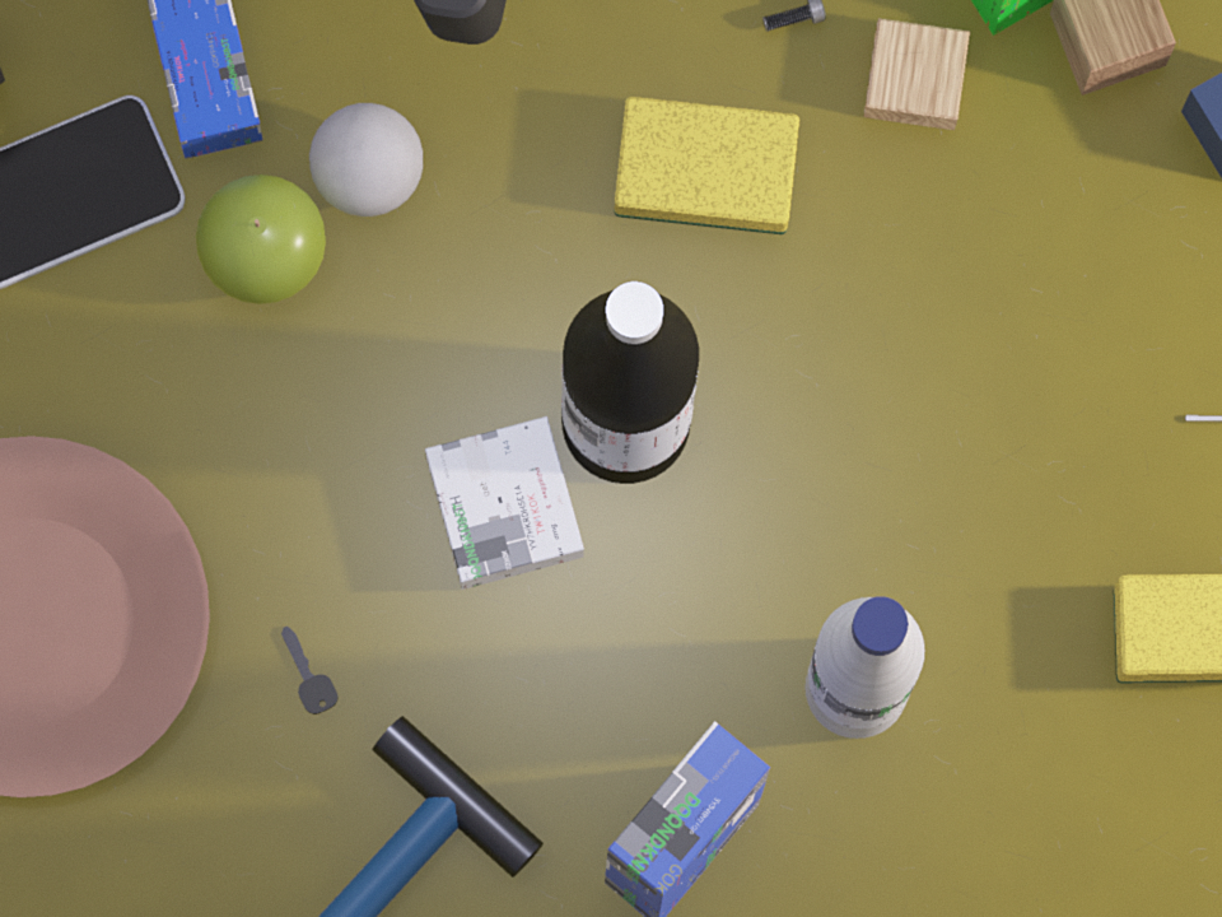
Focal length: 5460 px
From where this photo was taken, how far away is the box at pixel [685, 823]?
About 9.8 ft
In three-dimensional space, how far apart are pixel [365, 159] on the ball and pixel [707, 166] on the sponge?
About 0.7 ft
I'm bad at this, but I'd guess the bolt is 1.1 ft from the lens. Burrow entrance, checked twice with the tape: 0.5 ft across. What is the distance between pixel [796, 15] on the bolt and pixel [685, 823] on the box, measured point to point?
About 1.7 ft
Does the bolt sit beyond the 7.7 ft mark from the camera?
Yes
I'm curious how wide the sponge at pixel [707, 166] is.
About 0.2 ft
